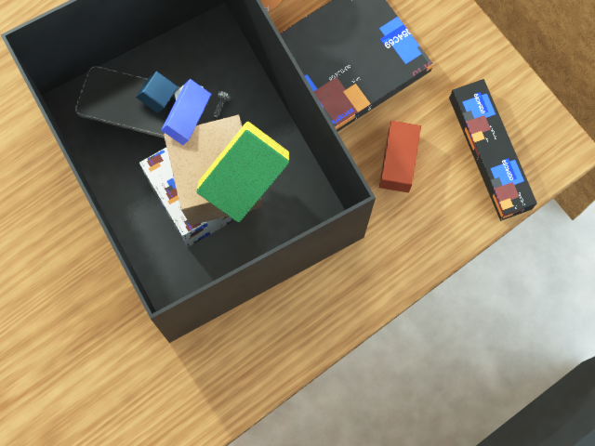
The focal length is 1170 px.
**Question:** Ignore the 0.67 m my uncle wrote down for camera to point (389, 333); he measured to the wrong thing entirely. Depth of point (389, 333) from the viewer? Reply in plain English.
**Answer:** The range from the camera to point (389, 333) is 2.41 m.

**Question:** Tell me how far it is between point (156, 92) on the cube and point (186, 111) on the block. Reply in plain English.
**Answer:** A straight line from point (156, 92) on the cube to point (186, 111) on the block would be 0.08 m long.

